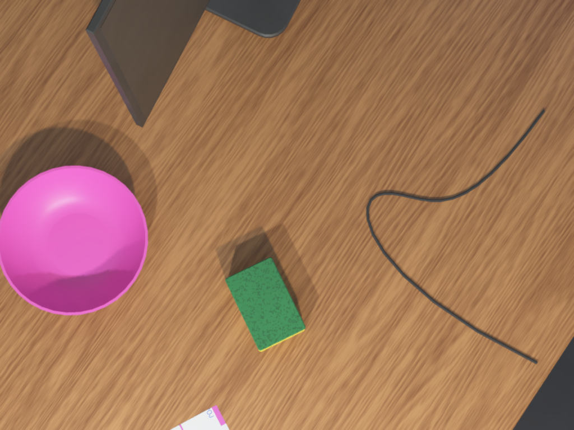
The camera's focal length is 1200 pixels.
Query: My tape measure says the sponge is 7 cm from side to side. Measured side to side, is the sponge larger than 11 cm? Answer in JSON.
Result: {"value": false}
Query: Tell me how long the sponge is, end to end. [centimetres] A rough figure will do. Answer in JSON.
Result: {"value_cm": 11}
